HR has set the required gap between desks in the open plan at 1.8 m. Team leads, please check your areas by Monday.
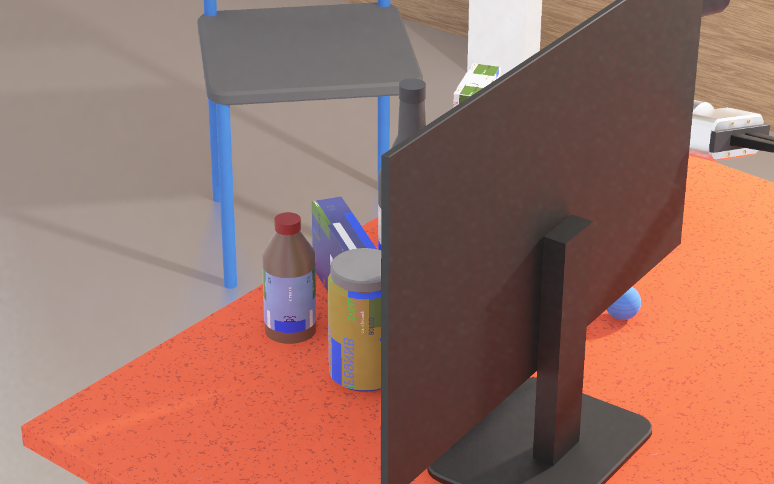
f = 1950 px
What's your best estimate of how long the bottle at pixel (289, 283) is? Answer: Around 0.16 m long.
